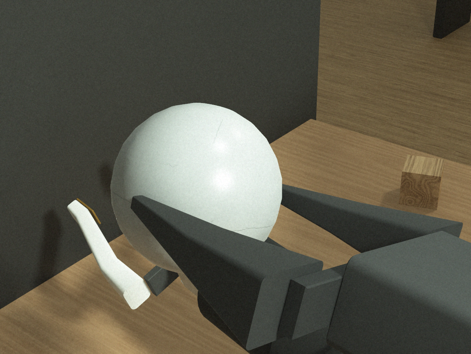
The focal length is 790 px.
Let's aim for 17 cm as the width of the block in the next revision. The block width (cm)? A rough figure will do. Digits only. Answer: 4
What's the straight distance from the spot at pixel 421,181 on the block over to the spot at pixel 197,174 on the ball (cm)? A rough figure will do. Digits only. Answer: 53
